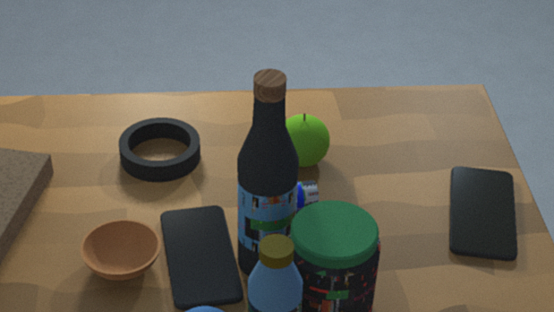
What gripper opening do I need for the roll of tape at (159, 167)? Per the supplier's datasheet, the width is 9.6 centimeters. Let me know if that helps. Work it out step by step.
Real span = 9.6 cm, as given
Answer: 9.6 cm
